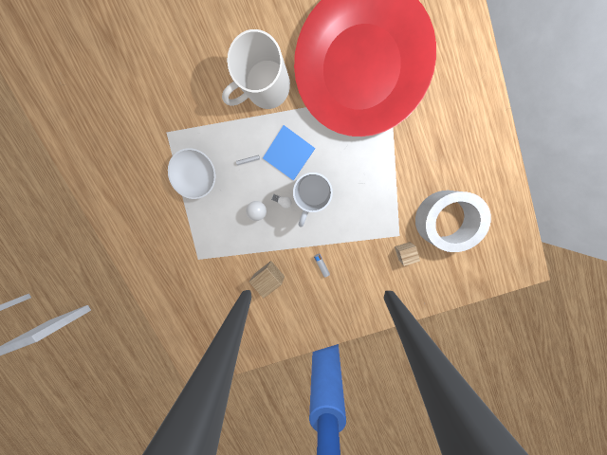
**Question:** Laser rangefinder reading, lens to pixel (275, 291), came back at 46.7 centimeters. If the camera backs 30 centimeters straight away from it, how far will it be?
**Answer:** 76.7 centimeters

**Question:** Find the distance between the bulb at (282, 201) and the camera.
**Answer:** 40.8 centimeters

